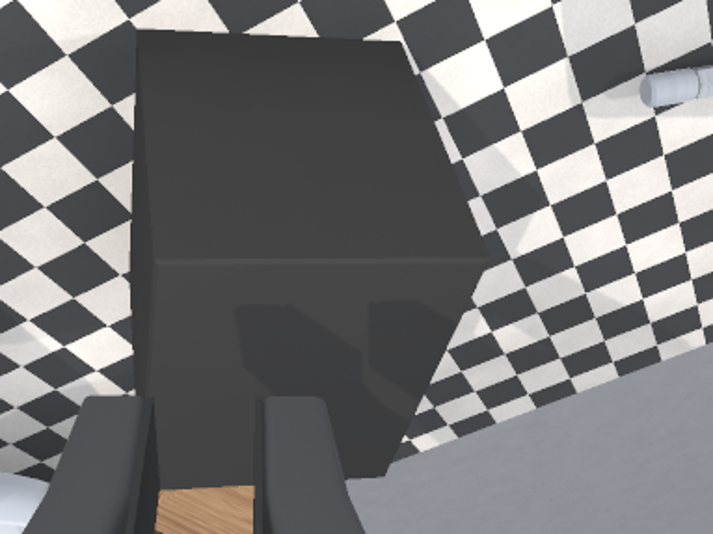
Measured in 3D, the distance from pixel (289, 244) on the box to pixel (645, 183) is 6.7 inches.
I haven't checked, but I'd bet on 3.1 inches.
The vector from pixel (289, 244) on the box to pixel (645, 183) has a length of 6.7 inches.
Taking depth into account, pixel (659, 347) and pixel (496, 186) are 5.6 inches apart.
